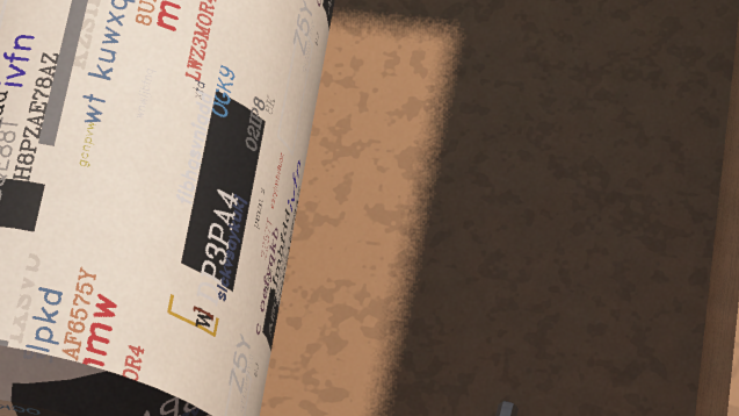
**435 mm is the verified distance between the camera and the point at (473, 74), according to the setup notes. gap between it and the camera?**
Using the given value, 435 mm.

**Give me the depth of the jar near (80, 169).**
300 mm from the camera.

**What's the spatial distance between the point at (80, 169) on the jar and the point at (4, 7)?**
I get 29 mm.

